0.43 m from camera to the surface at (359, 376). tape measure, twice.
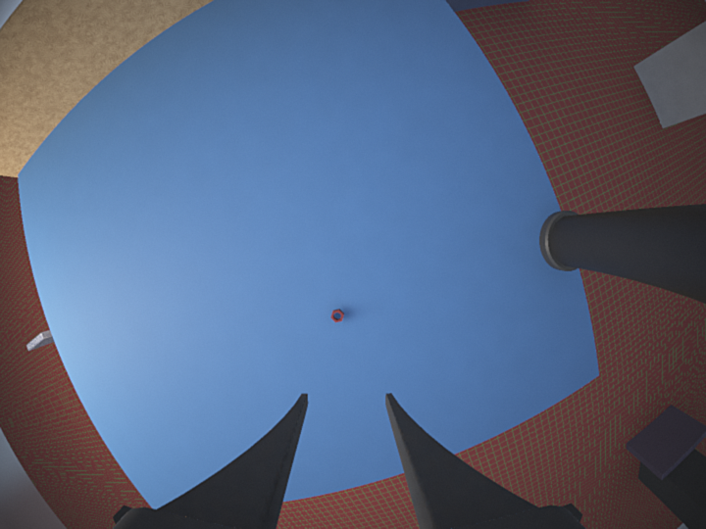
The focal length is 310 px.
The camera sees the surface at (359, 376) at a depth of 0.43 m.
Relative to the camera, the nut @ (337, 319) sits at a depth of 0.42 m.
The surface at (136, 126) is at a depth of 0.42 m.
